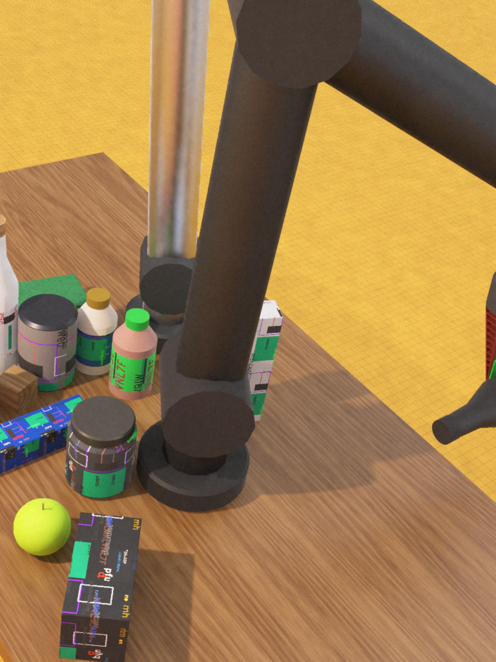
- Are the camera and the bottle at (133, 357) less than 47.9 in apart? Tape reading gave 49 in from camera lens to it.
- no
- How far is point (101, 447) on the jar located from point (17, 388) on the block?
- 7.5 in
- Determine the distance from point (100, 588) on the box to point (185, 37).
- 24.7 in
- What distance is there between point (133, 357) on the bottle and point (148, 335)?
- 1.4 in
